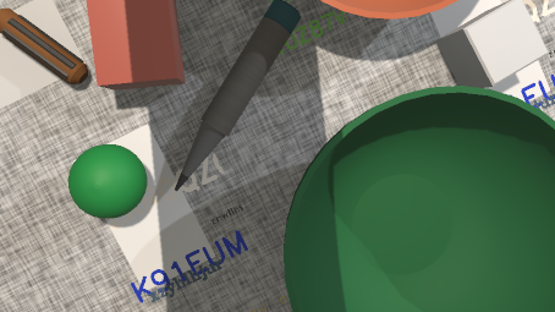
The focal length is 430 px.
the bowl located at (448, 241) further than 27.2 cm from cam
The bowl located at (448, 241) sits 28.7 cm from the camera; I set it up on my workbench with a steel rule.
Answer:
Yep
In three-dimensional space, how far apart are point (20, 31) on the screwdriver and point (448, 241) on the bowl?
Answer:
Around 29.2 cm
